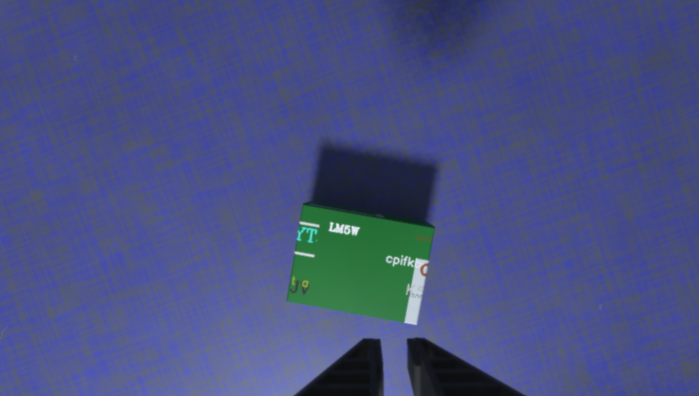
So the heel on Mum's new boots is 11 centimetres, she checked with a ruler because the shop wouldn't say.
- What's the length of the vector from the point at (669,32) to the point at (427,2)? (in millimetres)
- 156 millimeters
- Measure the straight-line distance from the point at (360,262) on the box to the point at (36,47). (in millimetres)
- 258 millimeters
